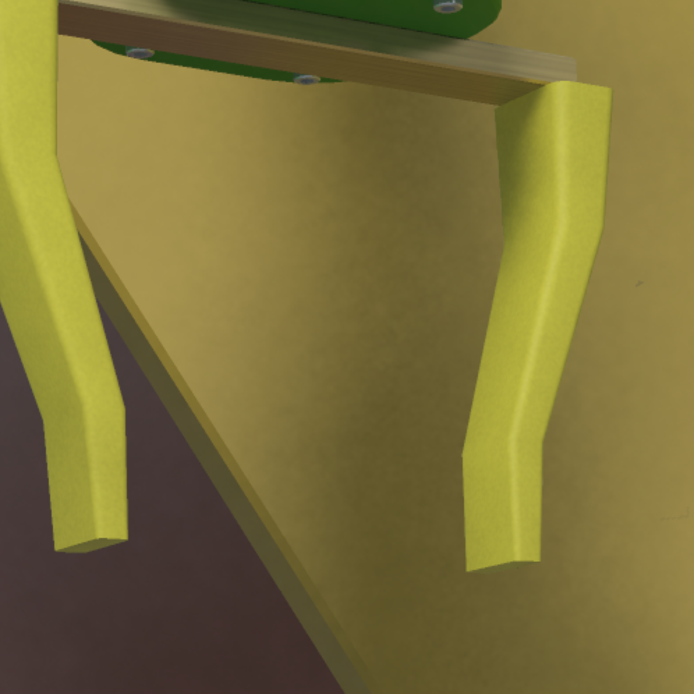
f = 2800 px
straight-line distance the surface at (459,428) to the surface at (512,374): 7 in
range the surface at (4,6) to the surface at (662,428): 10 in
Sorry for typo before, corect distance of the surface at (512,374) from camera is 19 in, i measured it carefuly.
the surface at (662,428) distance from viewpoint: 25 in
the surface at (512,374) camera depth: 19 in
